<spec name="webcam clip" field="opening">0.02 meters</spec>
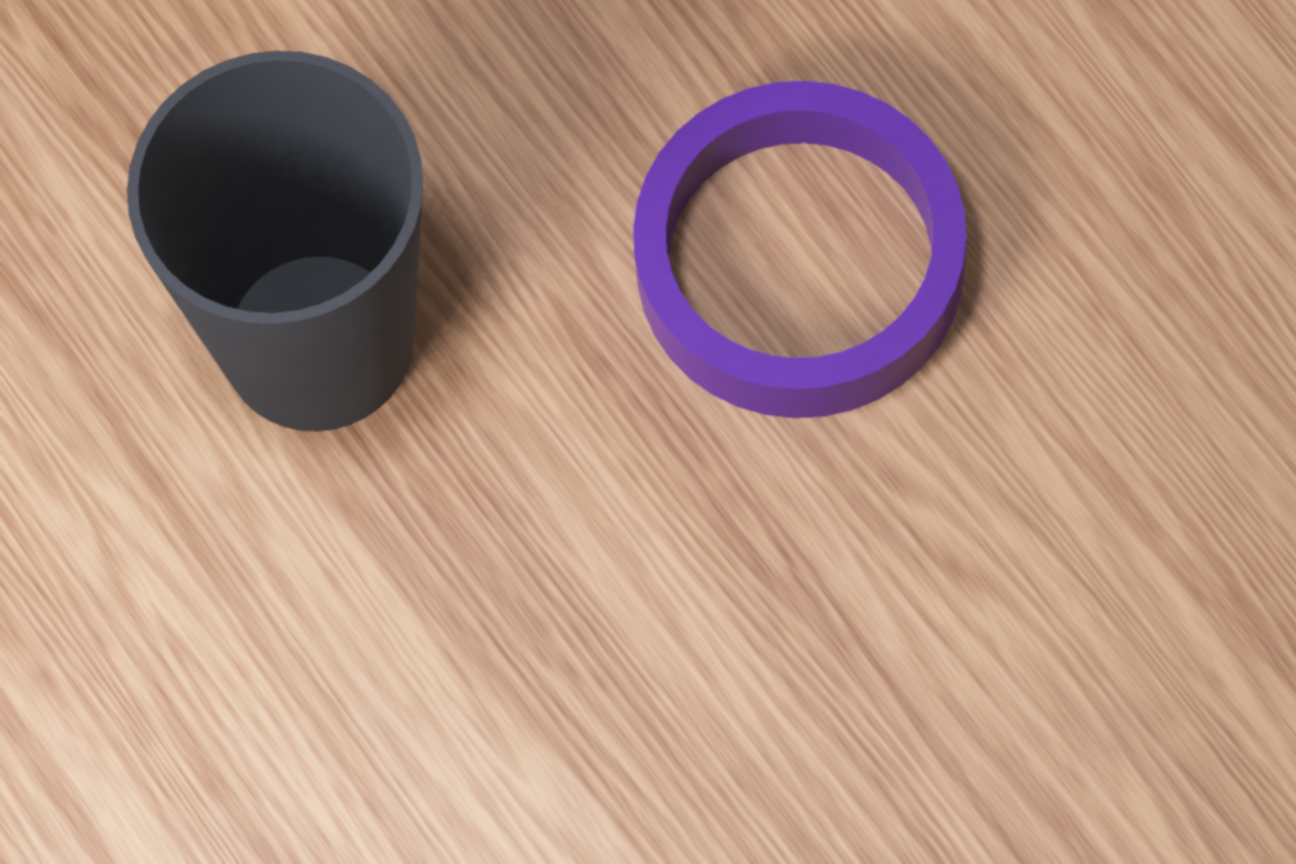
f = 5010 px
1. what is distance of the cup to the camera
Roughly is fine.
1.4 meters
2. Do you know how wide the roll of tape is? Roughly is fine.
0.1 meters
